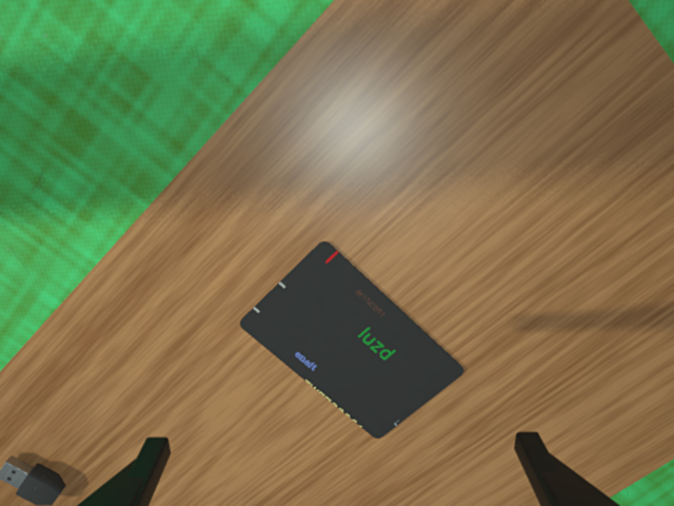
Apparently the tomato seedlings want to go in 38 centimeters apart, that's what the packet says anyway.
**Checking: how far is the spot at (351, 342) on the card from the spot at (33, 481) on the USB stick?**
approx 17 centimeters

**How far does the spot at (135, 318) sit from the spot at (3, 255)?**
Around 6 centimeters, point to point.

